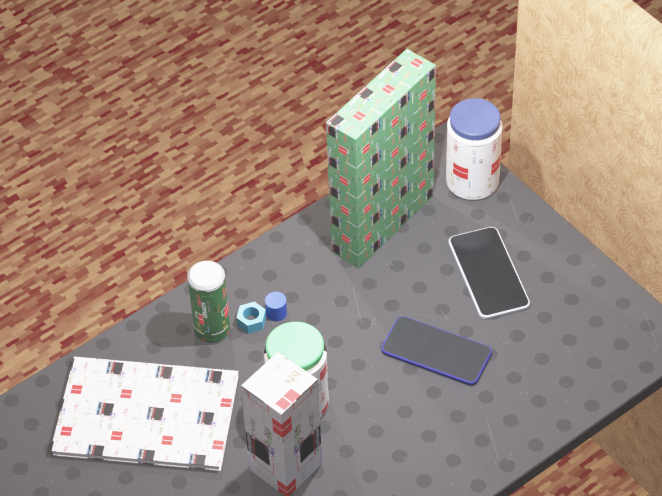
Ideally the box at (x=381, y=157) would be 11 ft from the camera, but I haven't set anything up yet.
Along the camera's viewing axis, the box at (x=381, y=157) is 9.9 ft out.
